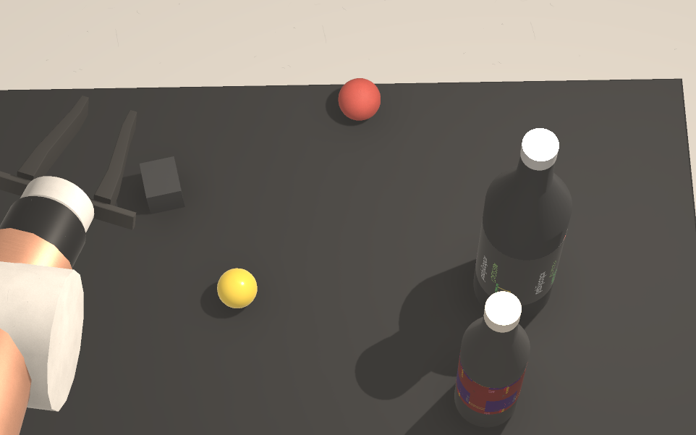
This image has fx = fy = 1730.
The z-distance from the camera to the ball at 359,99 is 1.72 m.
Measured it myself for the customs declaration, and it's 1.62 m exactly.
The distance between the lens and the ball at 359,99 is 1.62 m.
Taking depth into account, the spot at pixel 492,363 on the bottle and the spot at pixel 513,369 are 0.02 m apart.
